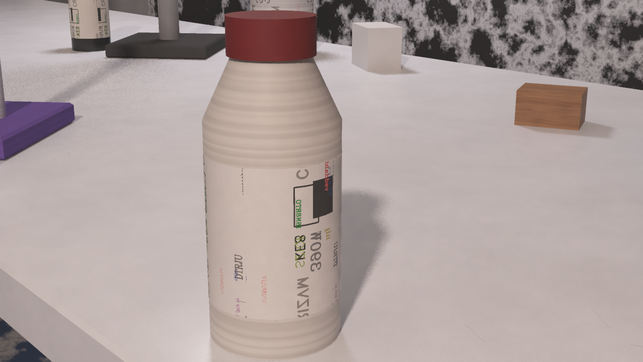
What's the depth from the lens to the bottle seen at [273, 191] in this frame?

27 cm

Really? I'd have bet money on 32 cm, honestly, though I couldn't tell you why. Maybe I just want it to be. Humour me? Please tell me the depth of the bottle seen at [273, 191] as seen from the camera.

27 cm

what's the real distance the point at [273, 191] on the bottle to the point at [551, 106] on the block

39 cm

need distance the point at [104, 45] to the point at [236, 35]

77 cm

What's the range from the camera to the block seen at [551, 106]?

61 cm

